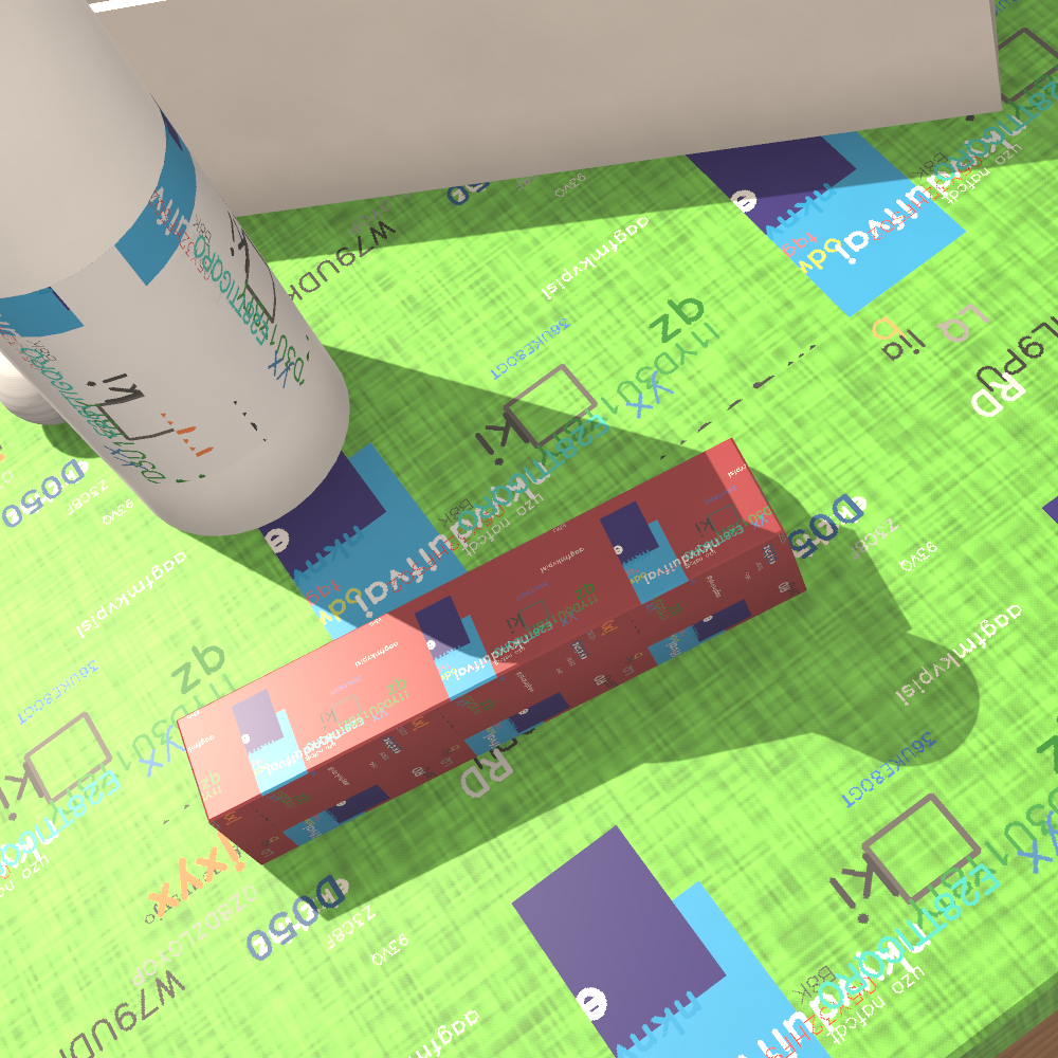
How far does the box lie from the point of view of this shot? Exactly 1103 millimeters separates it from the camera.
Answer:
According to the information above, 1103 millimeters.
